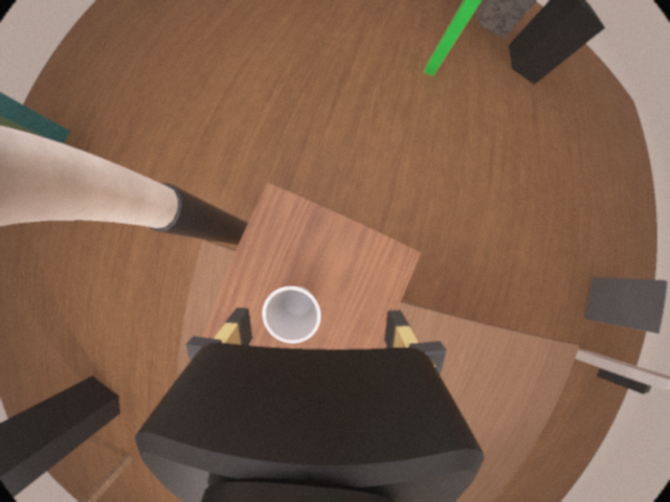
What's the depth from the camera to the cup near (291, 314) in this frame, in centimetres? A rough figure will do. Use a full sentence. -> The range from the camera to the cup near (291, 314) is 39 cm.
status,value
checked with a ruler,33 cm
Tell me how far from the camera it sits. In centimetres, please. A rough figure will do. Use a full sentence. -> The cup near (291, 314) has a depth from the camera of 33 cm.
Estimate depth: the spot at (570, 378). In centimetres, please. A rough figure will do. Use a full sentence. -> The range from the camera to the spot at (570, 378) is 102 cm.
